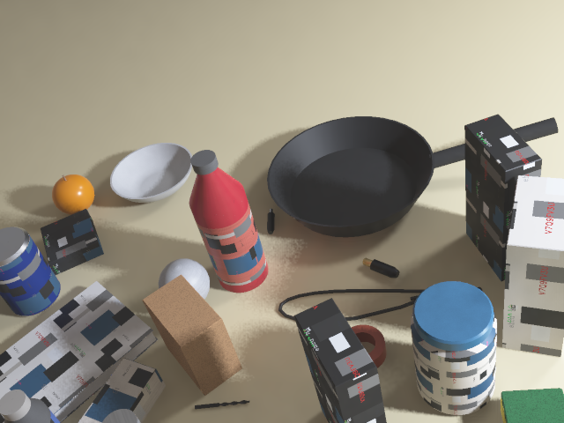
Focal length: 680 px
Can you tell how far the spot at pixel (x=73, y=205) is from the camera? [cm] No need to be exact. about 106cm
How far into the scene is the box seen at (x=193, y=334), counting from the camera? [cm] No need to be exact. about 75cm
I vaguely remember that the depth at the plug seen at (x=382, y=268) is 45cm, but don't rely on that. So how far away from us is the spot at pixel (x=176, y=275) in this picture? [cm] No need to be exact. about 86cm
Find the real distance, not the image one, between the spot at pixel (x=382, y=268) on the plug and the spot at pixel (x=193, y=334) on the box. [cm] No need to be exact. about 27cm
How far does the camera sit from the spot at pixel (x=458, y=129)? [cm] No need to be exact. about 106cm
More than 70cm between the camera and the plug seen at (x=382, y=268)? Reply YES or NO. YES
